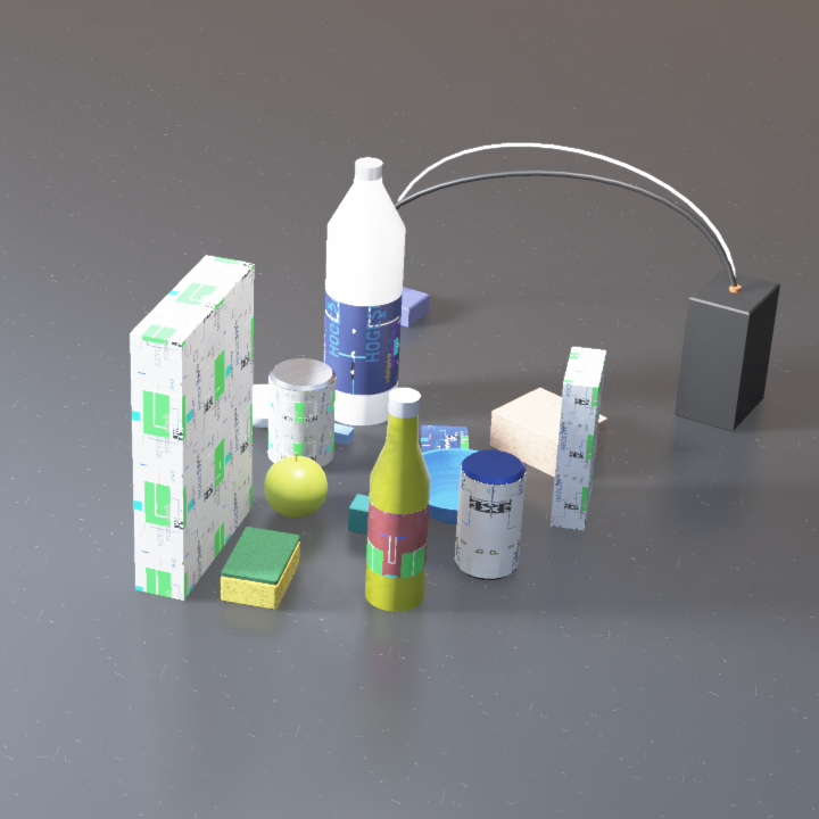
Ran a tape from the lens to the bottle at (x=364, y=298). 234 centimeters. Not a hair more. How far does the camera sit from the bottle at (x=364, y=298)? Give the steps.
Depth = 234.0 cm (from the question)
Answer: 234.0 cm
